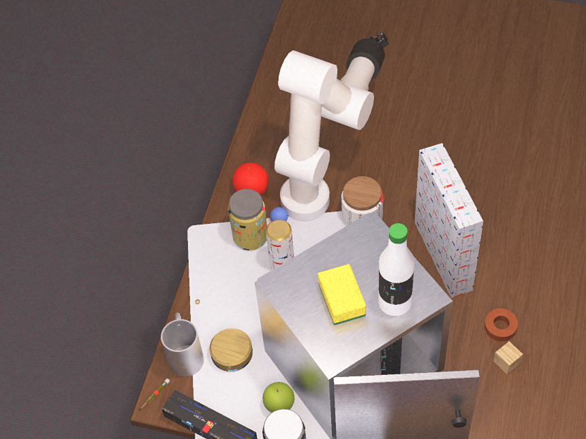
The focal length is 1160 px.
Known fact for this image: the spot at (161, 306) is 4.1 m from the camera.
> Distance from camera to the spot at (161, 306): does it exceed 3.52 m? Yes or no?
Yes
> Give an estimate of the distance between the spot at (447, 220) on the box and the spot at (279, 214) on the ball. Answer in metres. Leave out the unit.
0.52
